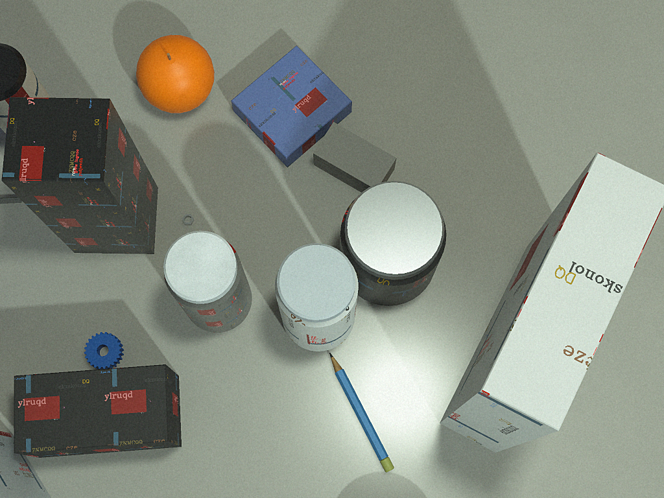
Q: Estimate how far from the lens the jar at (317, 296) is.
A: Around 31.1 inches.
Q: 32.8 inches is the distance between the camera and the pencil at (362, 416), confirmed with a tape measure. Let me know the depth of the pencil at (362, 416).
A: 32.8 inches.
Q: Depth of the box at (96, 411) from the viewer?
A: Around 30.4 inches.
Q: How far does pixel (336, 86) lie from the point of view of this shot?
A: Around 34.8 inches.
